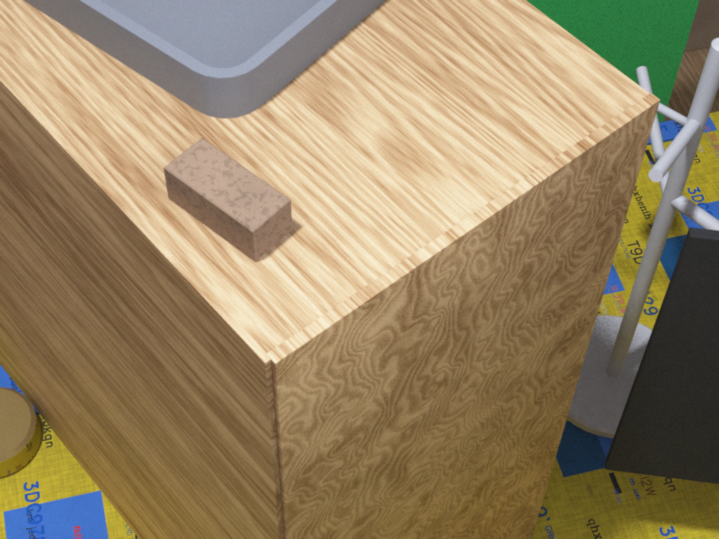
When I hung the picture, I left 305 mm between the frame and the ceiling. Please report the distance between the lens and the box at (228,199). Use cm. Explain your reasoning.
Real size: about 3.6 cm
Opposite edges: (207, 226), (248, 170)
Size in pixels = sqrt((248 - 207)^2 + (226 - 170)^2) = 69 px
Focal length: about 1290 px
Distance = focal length * real size / size in pixels = 1290 * 3.6 / 69 = 67.3 cm
